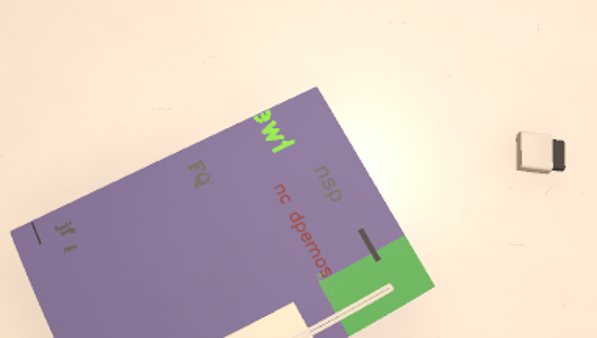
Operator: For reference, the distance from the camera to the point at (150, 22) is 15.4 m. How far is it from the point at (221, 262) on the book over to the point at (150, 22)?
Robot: 6.1 inches
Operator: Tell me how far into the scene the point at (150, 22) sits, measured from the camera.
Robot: I think there's been a mix-up: it looks like 15.4 inches, not 15.4 m.
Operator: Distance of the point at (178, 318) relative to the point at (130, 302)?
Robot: 1 inch
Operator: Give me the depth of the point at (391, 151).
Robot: 14.9 inches
